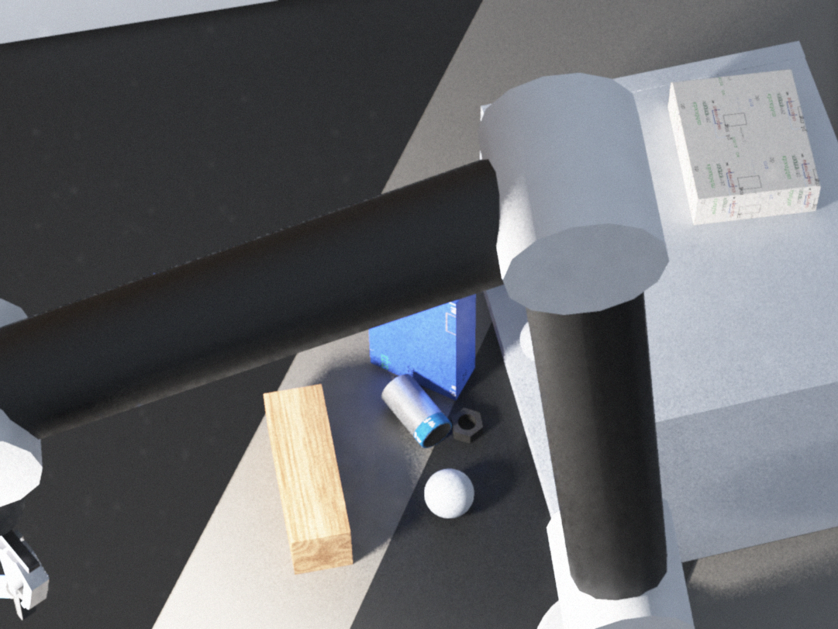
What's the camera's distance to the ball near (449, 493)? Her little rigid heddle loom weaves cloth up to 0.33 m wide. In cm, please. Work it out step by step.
Real size ≈ 4.1 cm
Opposite edges: (425, 493), (473, 493)
Size in pixels = 473 − 425 = 48 px
Focal length ≈ 2690 px
Distance = focal length × real size ÷ size in pixels = 2690 × 4.1 ÷ 48 = 229.8 cm
